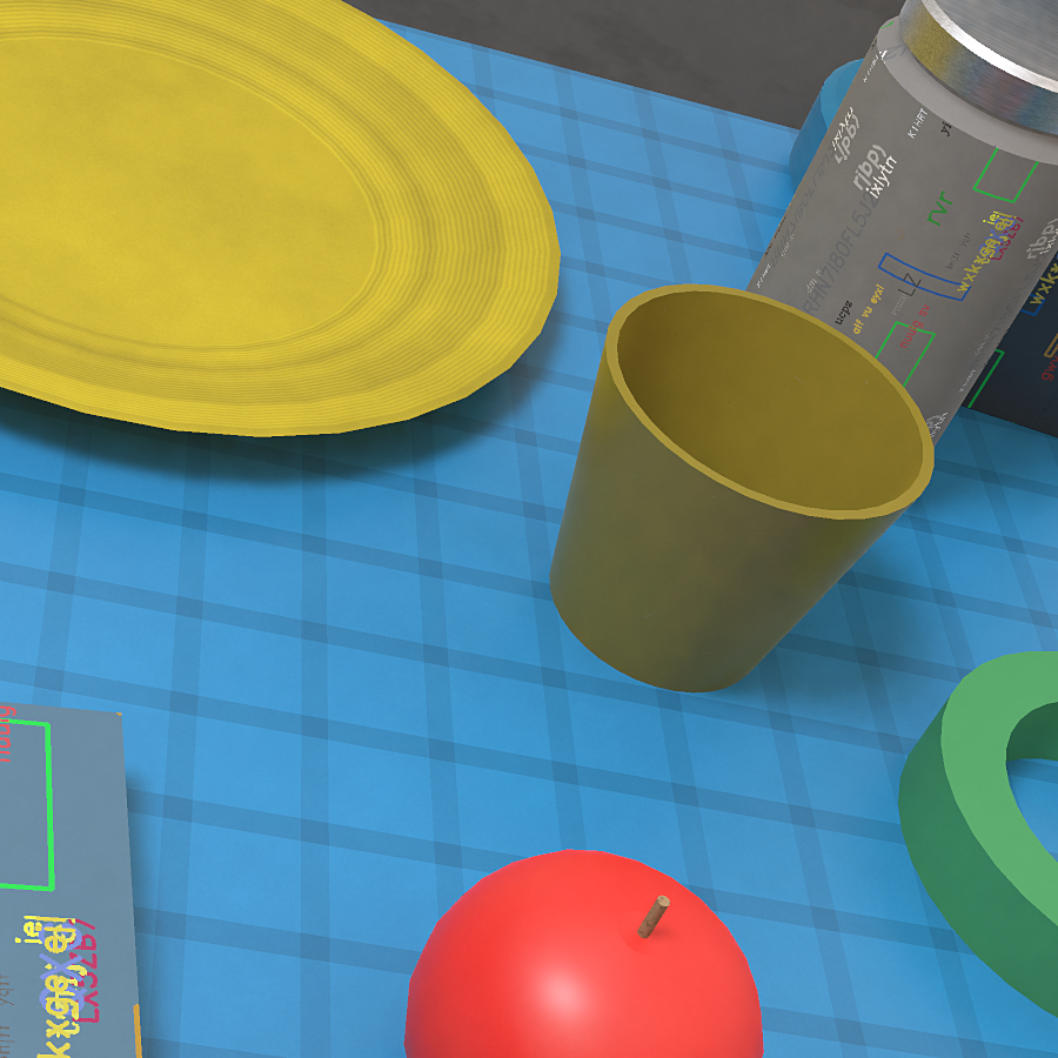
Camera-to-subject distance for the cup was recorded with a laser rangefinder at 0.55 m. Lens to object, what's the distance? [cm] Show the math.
Distance from the camera = 55.0 cm (as stated)
Answer: 55.0 cm
